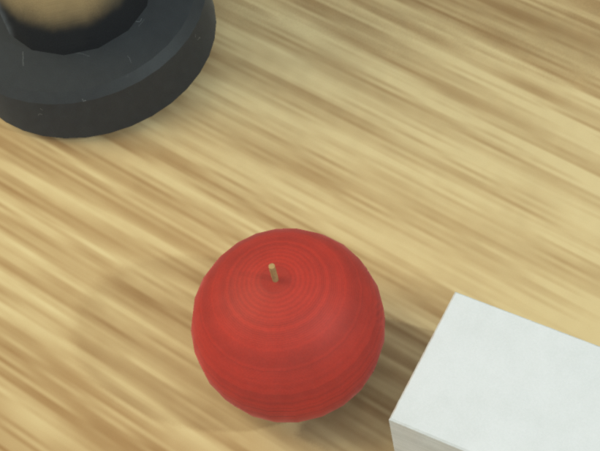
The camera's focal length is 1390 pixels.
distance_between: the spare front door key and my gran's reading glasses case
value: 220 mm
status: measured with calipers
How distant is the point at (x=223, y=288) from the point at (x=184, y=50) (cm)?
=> Close to 16.7 cm.
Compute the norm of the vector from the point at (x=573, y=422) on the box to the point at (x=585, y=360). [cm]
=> roughly 2.7 cm
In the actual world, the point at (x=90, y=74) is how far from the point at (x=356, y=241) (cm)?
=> Straight line: 15 cm.
